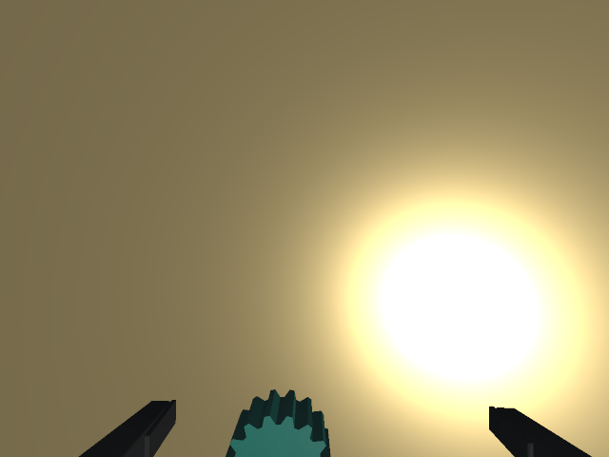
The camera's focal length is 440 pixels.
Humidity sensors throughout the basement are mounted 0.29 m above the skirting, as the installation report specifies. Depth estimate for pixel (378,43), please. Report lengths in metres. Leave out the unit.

0.15

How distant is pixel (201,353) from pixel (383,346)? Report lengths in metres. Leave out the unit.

0.063

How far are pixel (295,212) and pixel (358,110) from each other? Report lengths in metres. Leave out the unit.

0.041

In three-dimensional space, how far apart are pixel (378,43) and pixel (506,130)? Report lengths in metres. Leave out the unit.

0.053

